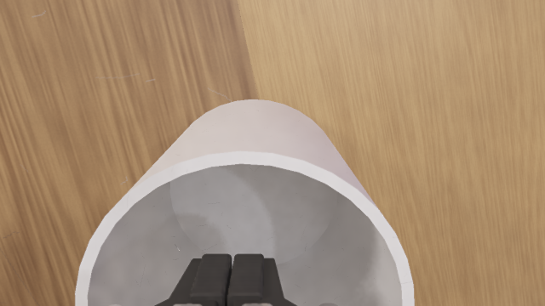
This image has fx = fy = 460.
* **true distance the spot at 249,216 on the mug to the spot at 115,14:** 4.3in
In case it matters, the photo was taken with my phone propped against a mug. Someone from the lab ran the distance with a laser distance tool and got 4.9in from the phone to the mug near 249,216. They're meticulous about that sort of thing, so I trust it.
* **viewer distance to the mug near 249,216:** 4.9in
